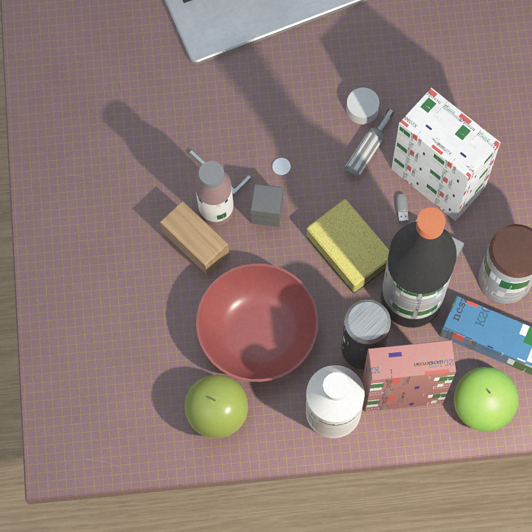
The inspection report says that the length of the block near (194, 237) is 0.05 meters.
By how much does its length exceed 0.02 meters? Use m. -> 0.03
